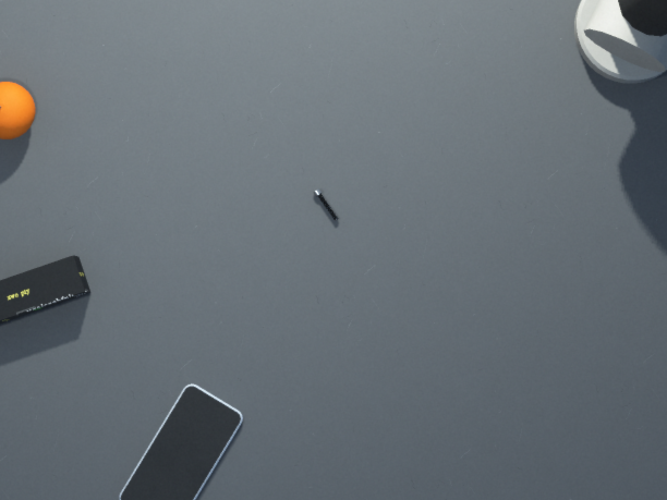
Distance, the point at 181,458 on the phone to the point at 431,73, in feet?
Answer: About 2 ft.
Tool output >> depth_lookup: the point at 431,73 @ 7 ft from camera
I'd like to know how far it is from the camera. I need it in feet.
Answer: 7 ft.
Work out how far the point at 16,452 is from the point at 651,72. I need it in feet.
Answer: About 3 ft.
